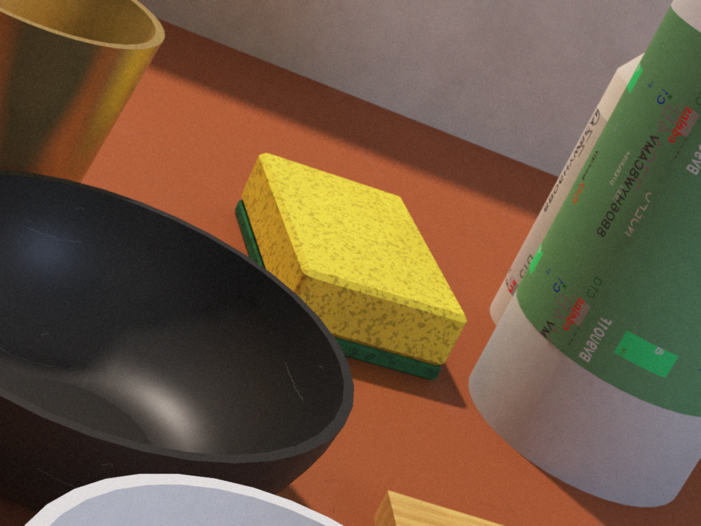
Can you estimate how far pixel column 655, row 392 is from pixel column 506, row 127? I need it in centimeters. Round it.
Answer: It comes to 36 cm.
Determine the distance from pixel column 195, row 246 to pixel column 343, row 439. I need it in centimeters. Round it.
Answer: About 8 cm.
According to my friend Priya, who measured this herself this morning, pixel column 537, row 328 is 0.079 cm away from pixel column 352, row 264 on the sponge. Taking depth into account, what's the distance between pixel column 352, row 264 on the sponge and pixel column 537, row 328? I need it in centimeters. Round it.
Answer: About 7 cm, going by the photo. Is 0.079 cm a typo?
